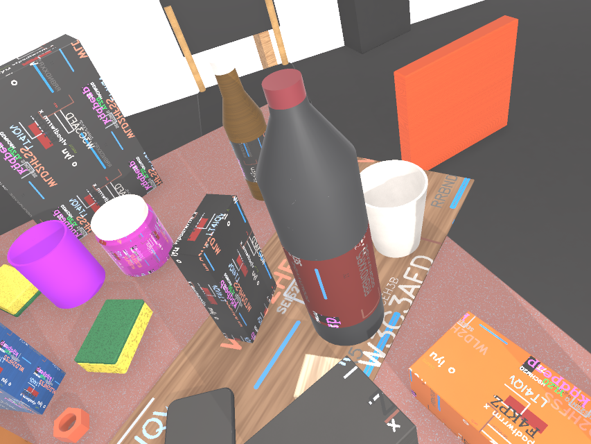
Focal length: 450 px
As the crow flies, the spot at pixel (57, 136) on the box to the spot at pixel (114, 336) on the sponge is 32 centimeters.
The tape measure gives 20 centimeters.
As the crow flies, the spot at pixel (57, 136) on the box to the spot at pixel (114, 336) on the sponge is 20 centimeters.
